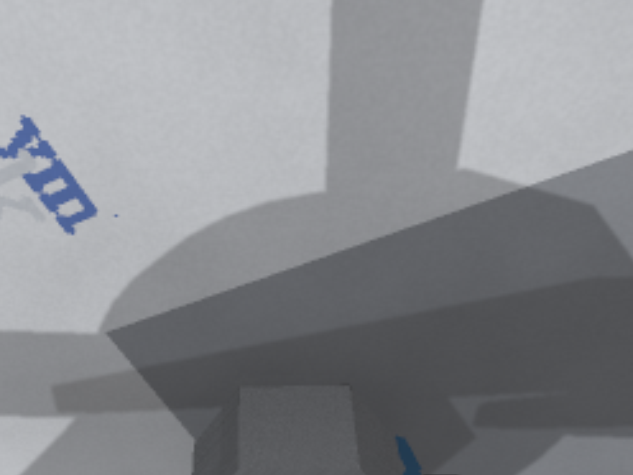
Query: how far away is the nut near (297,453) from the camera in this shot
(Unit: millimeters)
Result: ~120mm
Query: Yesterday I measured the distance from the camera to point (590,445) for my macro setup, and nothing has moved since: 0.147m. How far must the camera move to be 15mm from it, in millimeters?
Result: 132mm
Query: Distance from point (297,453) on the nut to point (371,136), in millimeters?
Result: ~51mm
